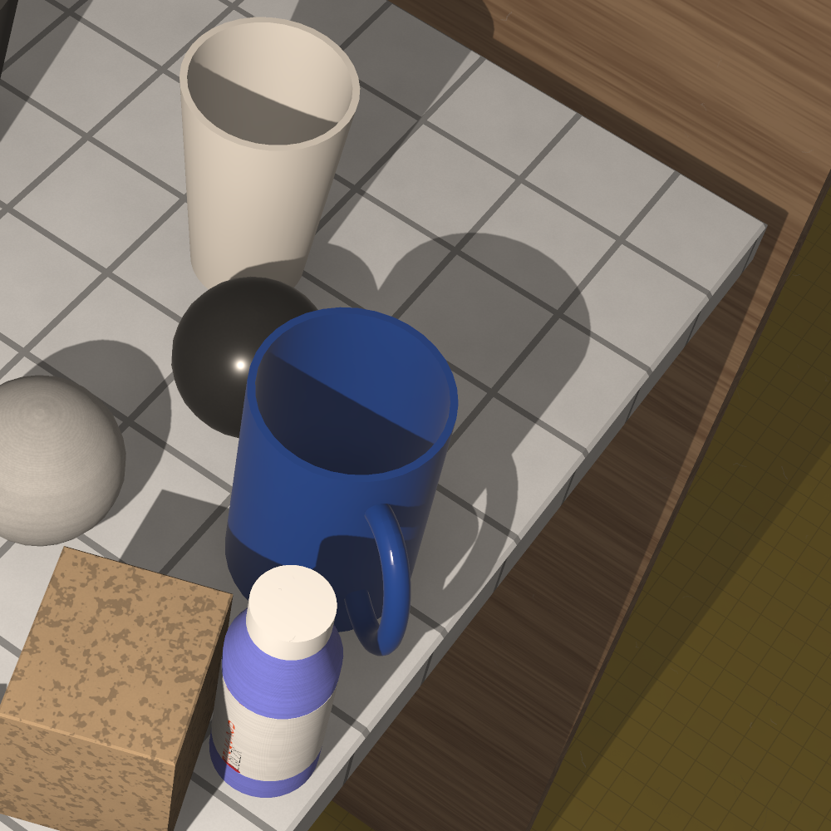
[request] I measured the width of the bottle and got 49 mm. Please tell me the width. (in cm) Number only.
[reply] 4.9
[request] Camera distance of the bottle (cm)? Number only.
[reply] 87.3
